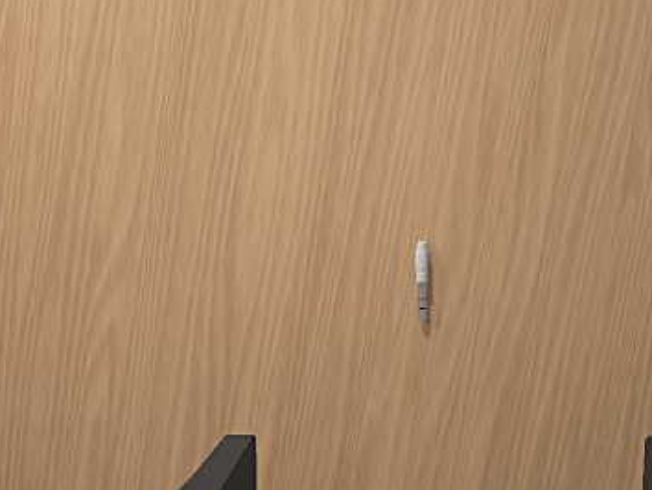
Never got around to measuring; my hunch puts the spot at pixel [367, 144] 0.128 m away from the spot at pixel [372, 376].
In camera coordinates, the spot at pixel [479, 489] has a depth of 0.434 m.
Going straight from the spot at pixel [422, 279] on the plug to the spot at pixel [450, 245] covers 0.034 m.
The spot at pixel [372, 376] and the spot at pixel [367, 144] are 0.182 m apart.
